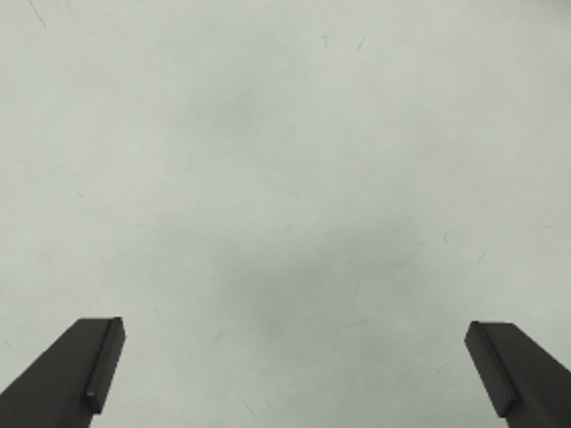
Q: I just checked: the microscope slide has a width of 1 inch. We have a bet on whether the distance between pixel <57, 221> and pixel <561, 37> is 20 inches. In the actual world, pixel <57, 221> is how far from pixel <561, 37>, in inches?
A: 10.4
